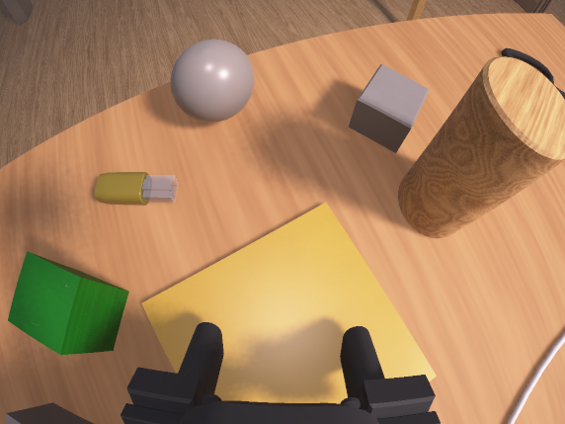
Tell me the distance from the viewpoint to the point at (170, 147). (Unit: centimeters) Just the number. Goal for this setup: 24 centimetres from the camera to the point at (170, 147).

16.1

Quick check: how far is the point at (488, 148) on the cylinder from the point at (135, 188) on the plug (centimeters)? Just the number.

14.3

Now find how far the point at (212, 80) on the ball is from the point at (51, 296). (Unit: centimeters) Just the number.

11

